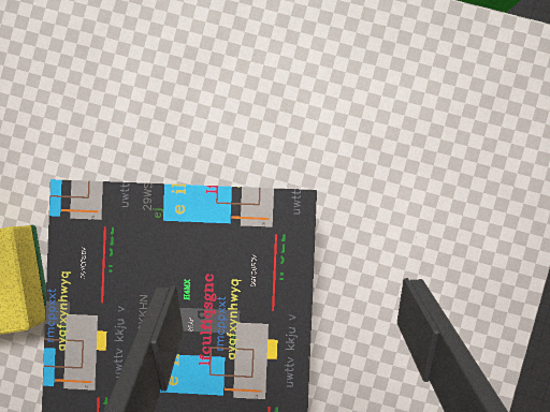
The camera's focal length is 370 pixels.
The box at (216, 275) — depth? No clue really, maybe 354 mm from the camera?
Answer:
The camera sees the box at (216, 275) at a depth of 288 mm.
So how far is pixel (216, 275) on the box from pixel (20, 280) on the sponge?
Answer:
Measured in 3D, the distance from pixel (216, 275) on the box to pixel (20, 280) on the sponge is 189 mm.
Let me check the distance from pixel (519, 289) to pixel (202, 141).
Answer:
Straight-line distance, pixel (519, 289) to pixel (202, 141): 336 mm.
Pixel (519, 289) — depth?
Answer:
The camera is separated from pixel (519, 289) by 355 mm.
